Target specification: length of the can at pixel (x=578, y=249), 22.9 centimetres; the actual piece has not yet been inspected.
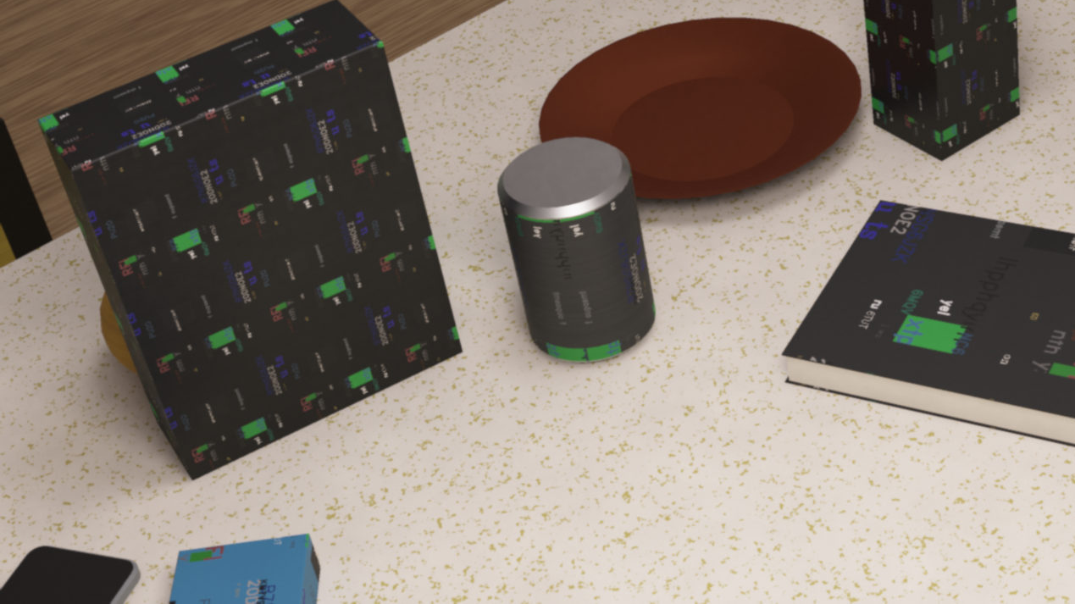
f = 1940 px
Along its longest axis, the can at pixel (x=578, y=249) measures 12.6 centimetres.
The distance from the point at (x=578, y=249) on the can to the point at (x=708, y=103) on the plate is 27.2 centimetres.
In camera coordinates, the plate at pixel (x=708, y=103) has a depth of 128.6 centimetres.
